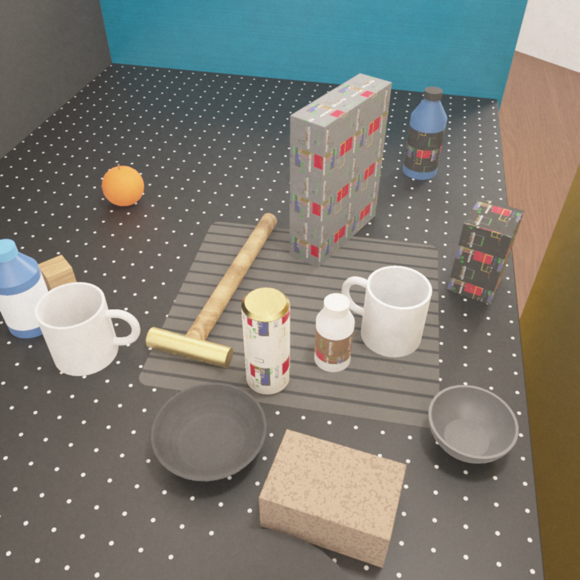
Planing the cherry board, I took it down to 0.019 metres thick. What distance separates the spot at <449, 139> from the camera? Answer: Roughly 1.183 metres.
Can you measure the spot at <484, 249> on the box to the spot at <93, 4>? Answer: I'd say 1.104 metres.
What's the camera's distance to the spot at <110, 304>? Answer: Depth: 0.822 metres.
